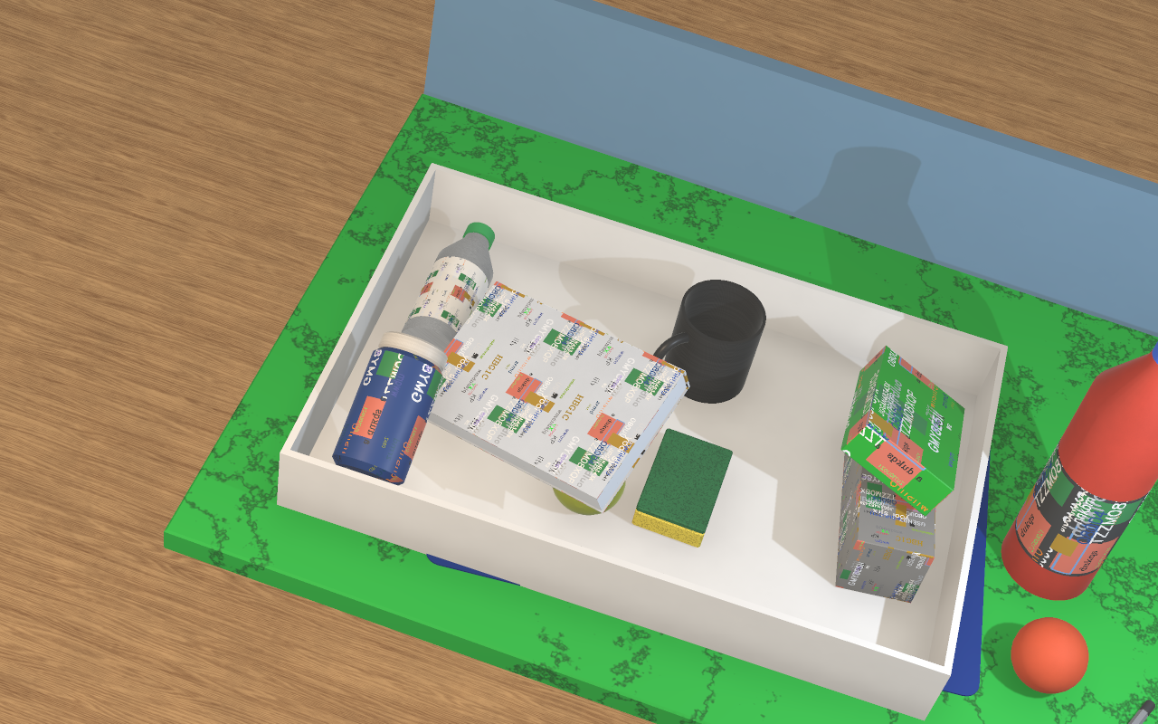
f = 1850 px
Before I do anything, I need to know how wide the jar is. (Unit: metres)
0.07
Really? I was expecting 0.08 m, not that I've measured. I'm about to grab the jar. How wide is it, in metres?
0.07
